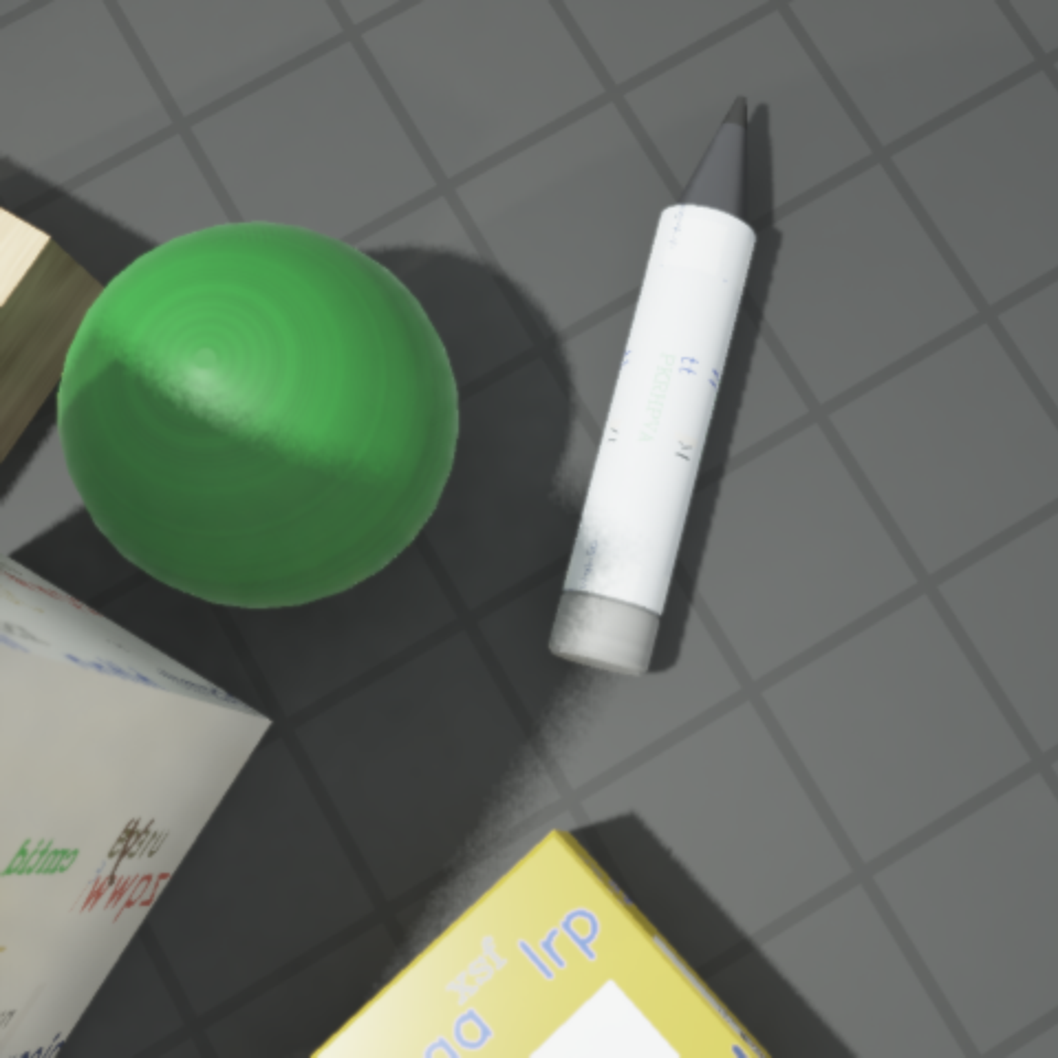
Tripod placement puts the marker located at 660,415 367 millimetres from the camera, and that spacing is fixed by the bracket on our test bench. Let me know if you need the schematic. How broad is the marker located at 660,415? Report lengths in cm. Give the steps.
Depth = 36.7 cm (your figure)
Endpoints: (623, 369), (715, 393)
Apparent size = sqrt((715 - 623)^2 + (393 - 369)^2) = 95 px
Focal length: about 1580 px
Actual size = depth * apparent size / focal length = 36.7 * 95 / 1580 = 2.2 cm
